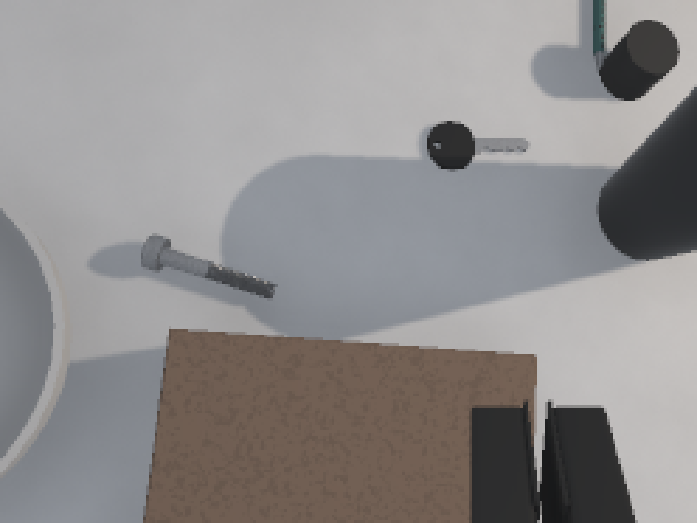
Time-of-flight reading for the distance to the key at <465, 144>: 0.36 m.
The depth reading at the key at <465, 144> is 0.36 m.
